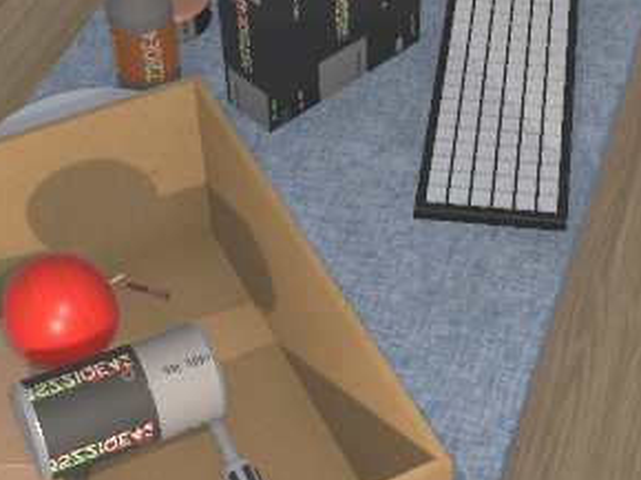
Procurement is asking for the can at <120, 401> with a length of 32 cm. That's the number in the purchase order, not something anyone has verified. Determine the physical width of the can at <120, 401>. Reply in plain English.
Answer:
Width-wise, the can at <120, 401> comes in at 6.3 cm.
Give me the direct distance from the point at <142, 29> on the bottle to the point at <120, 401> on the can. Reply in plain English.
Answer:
A string stretched from the point at <142, 29> on the bottle to the point at <120, 401> on the can would measure 47.5 cm.
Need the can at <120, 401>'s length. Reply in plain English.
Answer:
The longest visible dimension of the can at <120, 401> is 12.3 cm.
